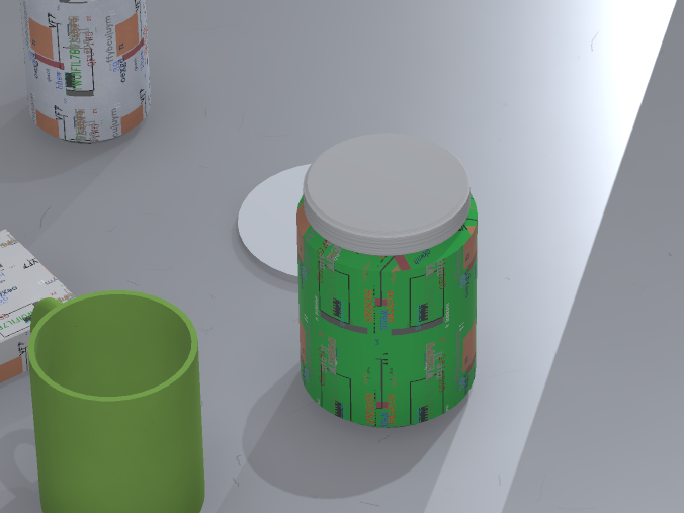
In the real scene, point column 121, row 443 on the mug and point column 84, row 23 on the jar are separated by 0.31 m, point to point.
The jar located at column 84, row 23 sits 2.08 m from the camera.
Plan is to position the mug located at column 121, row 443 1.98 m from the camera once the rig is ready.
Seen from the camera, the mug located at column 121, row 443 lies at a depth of 1.85 m.
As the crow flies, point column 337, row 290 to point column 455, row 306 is 0.06 m.
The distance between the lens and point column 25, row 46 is 2.12 m.
